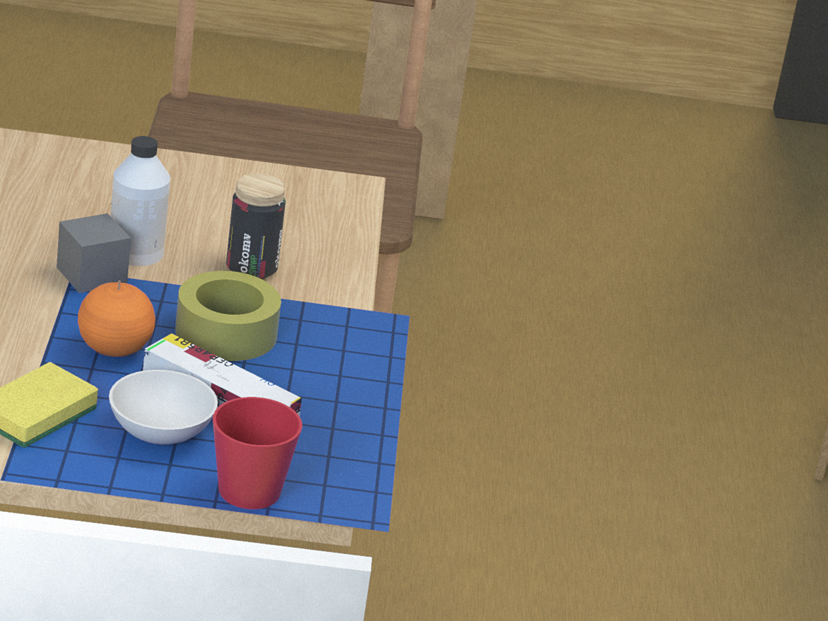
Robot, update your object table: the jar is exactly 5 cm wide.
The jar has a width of 5 cm.
